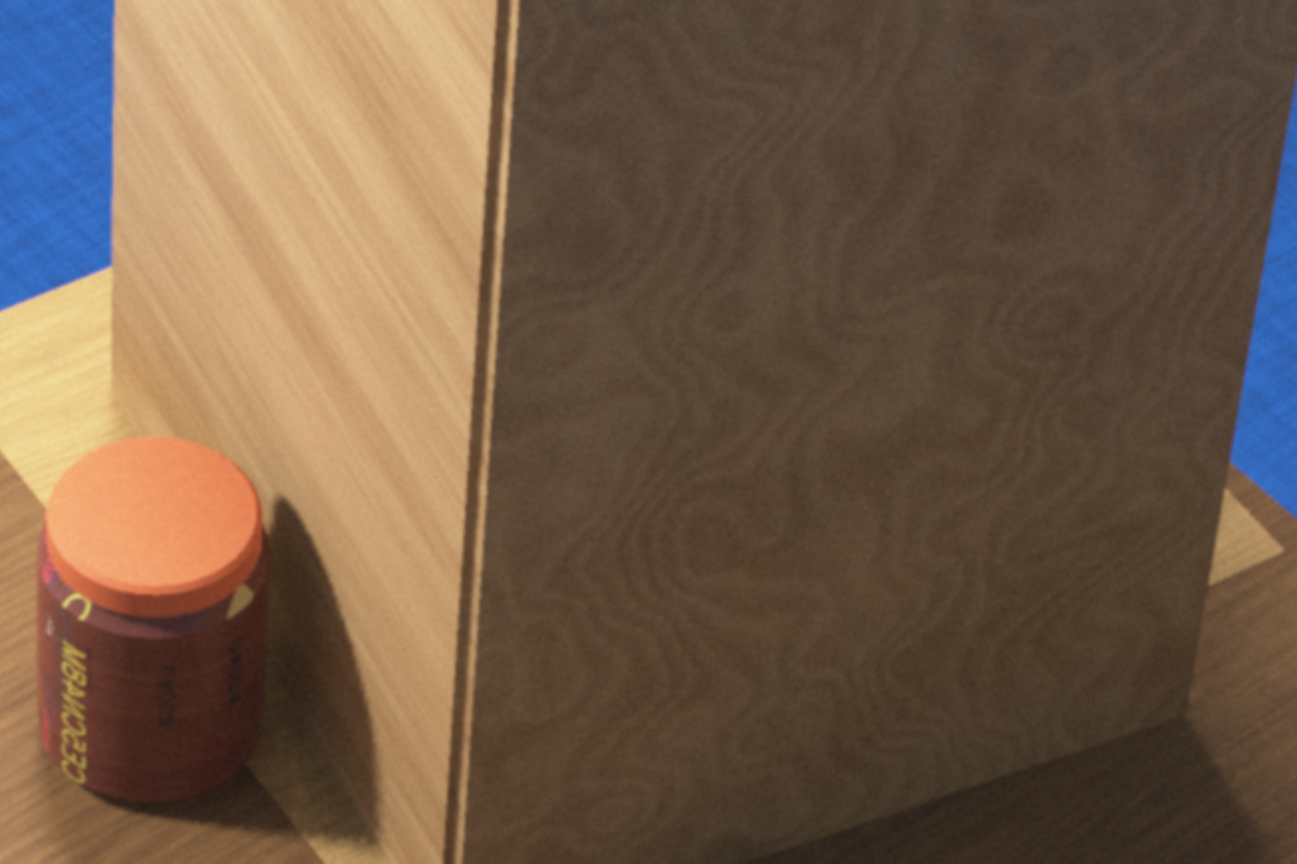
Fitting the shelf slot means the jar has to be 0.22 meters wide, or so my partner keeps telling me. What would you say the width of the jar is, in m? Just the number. 0.08
